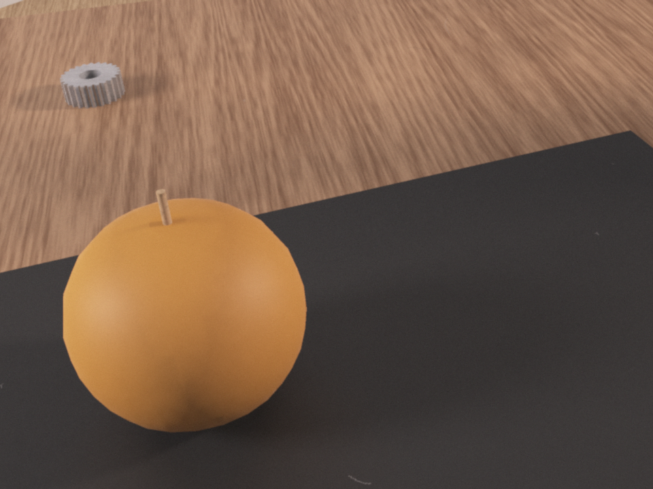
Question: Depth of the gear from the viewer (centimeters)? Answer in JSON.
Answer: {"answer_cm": 45.5}

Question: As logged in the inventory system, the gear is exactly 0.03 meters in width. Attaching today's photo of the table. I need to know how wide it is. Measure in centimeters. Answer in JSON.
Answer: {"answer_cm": 3}

